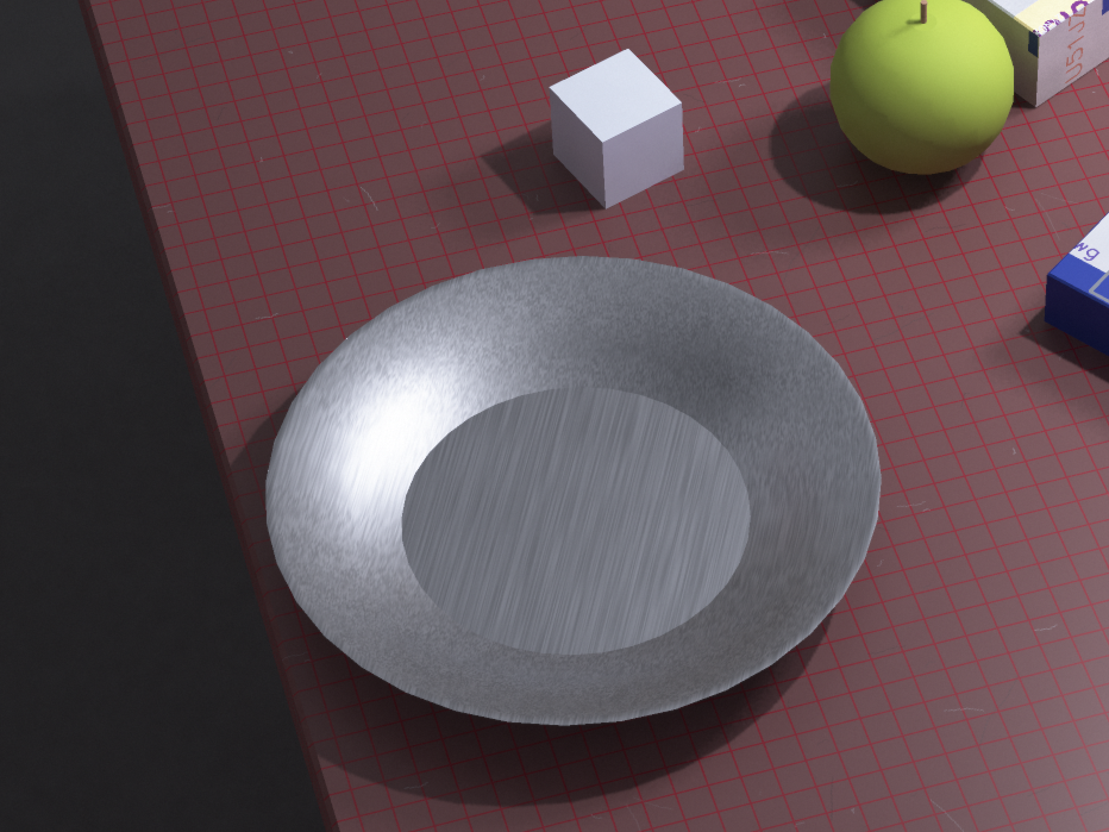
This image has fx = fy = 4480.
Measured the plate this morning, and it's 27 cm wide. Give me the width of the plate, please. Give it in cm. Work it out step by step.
Real size ≈ 27.0 cm, as given
So the width is 27.0 cm.
